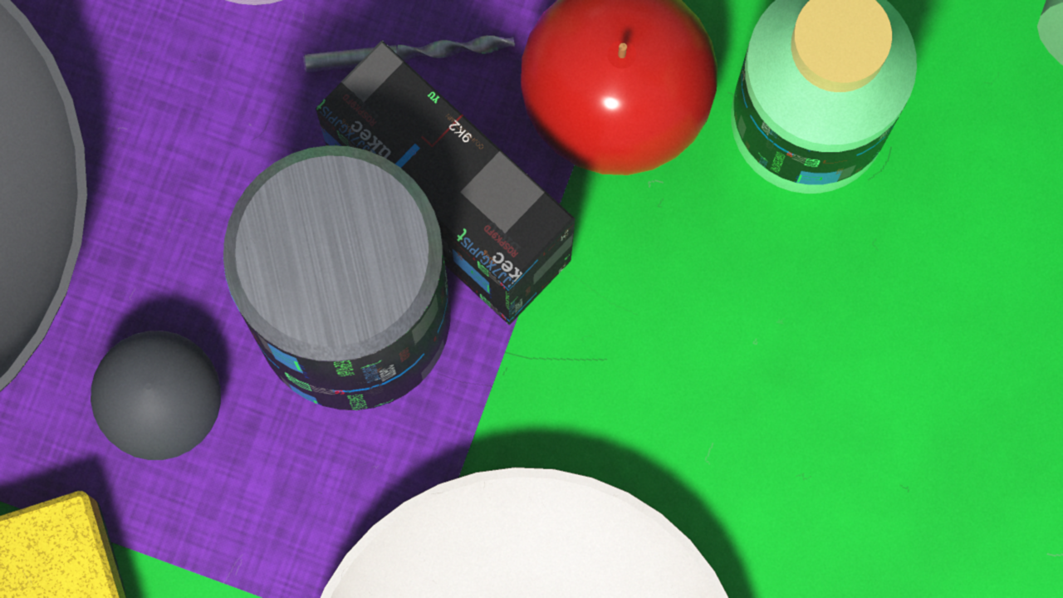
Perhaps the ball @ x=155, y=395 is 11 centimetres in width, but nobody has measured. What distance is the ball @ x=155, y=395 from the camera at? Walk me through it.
Actual size ≈ 4.2 cm
Edge pixels: (90, 395), (220, 395)
Size in the image = 220 - 90 = 130 px
Focal length ≈ 3070 px
Distance = focal length × actual size / size in the image = 3070 × 4.2 / 130 = 99.2 cm
